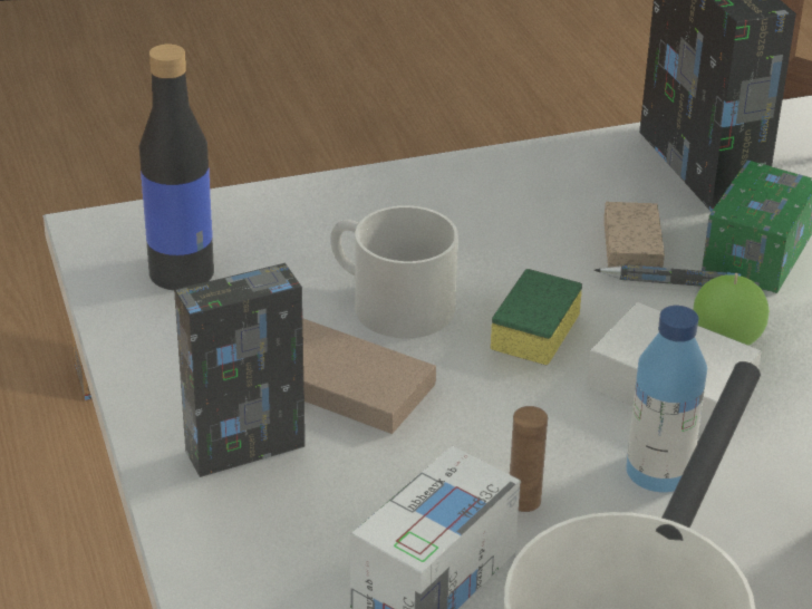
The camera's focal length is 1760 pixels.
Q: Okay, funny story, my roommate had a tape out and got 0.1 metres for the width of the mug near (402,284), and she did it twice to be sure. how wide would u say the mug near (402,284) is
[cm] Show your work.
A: True span = 10.0 cm (given)
Answer: 10.0 cm
